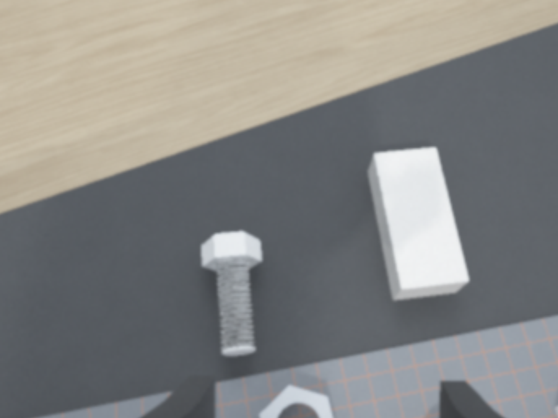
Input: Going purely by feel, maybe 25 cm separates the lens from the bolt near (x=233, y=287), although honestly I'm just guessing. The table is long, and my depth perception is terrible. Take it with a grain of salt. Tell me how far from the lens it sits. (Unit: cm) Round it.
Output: 35
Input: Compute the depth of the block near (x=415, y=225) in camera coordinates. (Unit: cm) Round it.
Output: 36
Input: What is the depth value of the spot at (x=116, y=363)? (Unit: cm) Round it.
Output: 35
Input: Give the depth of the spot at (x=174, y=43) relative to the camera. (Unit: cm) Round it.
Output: 135
